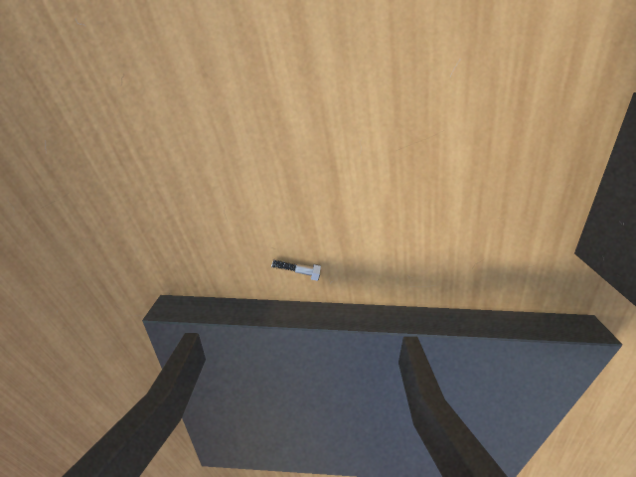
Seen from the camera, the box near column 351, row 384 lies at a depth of 18 cm.
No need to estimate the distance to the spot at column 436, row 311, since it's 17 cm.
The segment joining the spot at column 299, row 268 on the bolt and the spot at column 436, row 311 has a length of 8.1 cm.
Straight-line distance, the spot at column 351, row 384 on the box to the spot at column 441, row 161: 13.3 cm.
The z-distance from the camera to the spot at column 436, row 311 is 17 cm.
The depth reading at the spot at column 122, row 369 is 22 cm.
